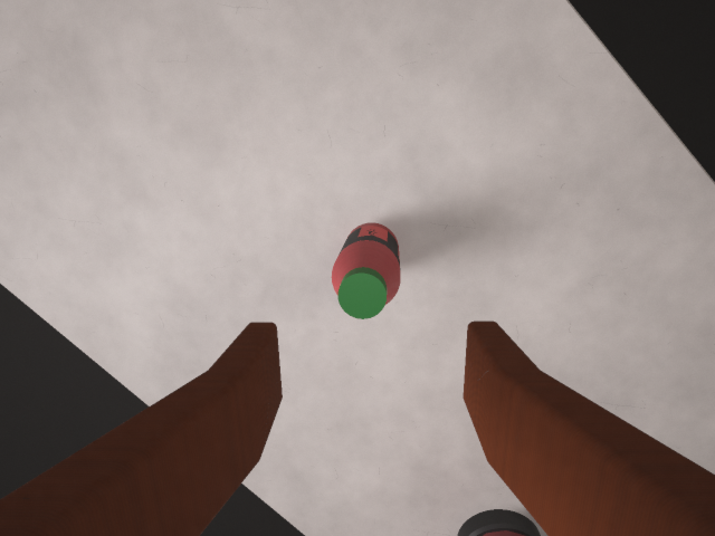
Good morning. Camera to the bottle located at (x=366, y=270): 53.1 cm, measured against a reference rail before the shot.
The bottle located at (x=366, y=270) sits 53.1 cm from the camera.
